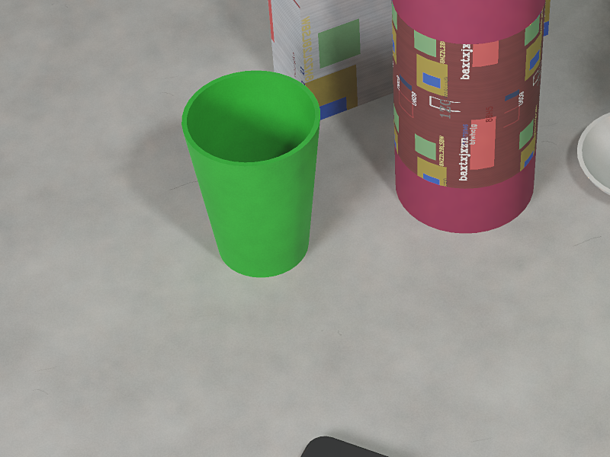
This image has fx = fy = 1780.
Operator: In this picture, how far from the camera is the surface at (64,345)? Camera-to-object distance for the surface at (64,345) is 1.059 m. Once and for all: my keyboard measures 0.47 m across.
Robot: It's 1.059 m, as stated.
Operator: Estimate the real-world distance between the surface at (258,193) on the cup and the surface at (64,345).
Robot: It comes to 0.152 m.
